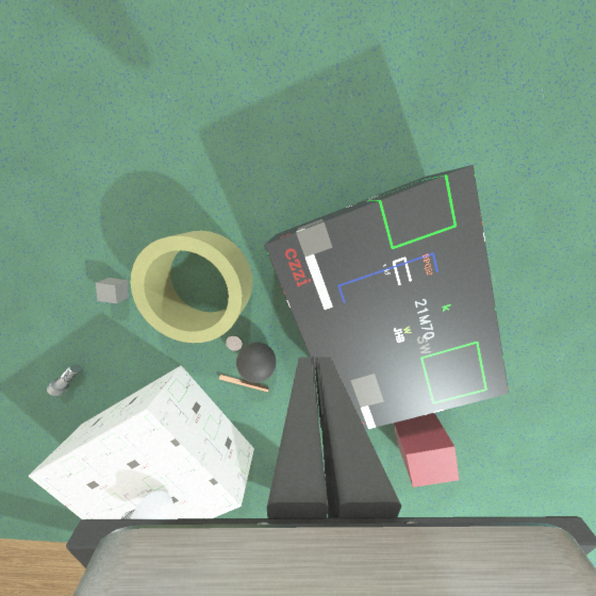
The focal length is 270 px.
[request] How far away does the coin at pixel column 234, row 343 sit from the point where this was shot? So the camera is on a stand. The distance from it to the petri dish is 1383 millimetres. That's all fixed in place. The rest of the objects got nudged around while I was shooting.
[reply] Around 306 millimetres
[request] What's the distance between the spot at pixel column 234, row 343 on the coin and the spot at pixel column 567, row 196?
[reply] Around 353 millimetres
